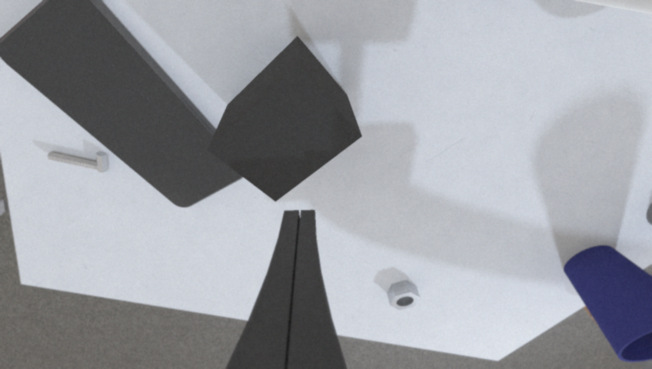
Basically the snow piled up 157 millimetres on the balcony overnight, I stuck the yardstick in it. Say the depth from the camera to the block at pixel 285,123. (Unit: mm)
167 mm
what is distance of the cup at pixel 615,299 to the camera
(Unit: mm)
313 mm
